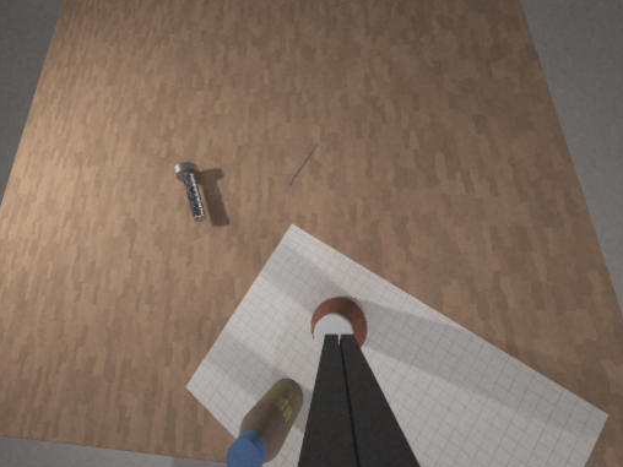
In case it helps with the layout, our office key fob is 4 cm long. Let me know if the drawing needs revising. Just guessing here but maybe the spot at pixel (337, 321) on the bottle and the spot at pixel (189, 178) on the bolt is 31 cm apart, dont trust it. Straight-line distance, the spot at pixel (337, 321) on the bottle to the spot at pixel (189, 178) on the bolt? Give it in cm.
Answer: Around 34.5 cm.
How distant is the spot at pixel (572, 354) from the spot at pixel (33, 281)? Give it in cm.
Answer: It's about 83.1 cm.
